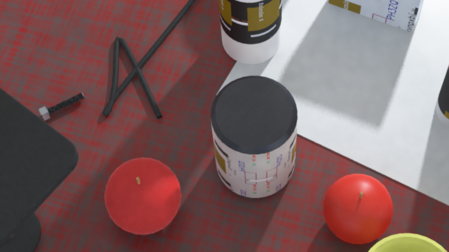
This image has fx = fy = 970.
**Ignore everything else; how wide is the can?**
Approximately 7.1cm

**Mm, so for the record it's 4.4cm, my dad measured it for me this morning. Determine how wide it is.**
4.4cm

